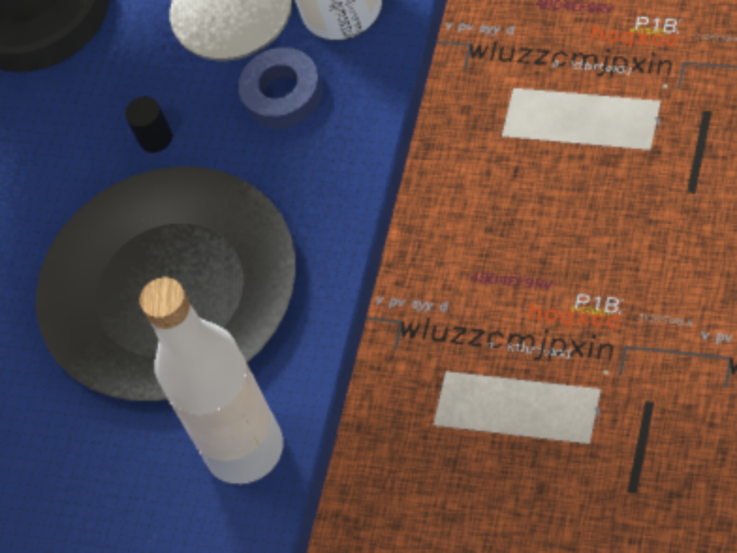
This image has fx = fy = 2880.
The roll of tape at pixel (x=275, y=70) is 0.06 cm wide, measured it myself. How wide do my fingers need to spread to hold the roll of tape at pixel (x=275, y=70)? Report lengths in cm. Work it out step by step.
0.06 cm can't be right, so I'll go by the picture.
Distance ~ 225.9 cm
Opposite edges: (244, 106), (316, 70)
Span in pixels = sqrt((316 - 244)**2 + (106 - 70)**2) = 80 px
Actual span = distance * span in pixels / focal length = 225.9 * 80 / 2880 = 6.3 cm
